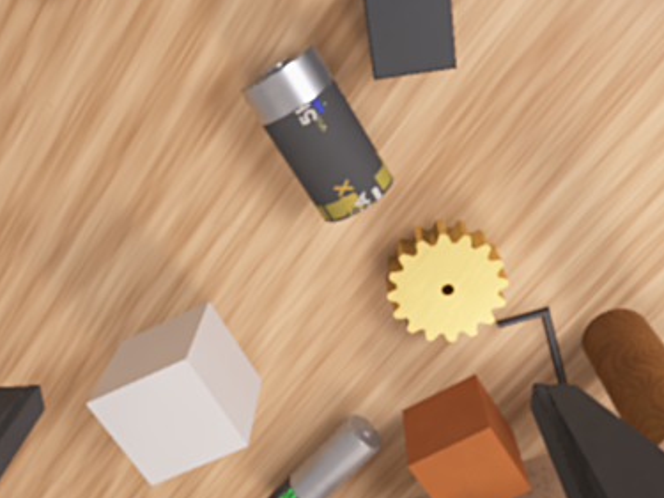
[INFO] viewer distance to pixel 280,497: 0.35 meters
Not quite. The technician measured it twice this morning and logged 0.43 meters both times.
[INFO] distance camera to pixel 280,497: 0.43 meters
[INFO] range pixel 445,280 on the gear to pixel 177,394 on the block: 0.15 meters
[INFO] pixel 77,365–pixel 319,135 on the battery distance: 0.21 meters
